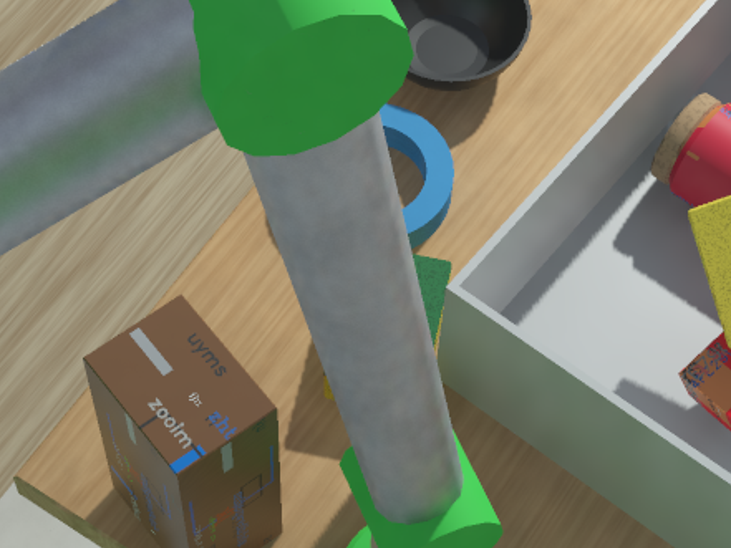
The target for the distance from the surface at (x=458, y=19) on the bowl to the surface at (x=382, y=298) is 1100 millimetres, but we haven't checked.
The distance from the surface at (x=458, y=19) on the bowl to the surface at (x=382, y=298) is 668 millimetres.
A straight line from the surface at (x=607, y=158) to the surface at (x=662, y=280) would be 94 millimetres long.
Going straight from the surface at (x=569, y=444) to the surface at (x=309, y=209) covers 543 millimetres.
